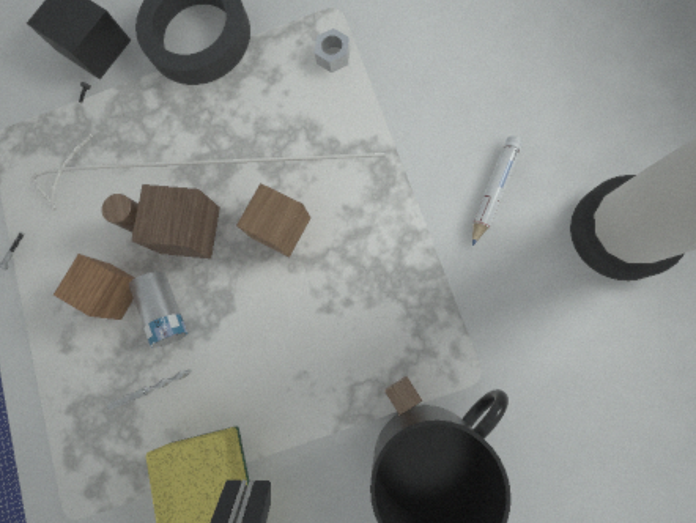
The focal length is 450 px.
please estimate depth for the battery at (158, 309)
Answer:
38.9 cm
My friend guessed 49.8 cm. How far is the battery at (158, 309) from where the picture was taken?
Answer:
38.9 cm
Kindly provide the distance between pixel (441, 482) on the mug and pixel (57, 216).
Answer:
44.2 cm
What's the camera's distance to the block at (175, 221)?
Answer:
38.2 cm
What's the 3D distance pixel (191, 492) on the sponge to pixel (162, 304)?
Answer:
15.6 cm
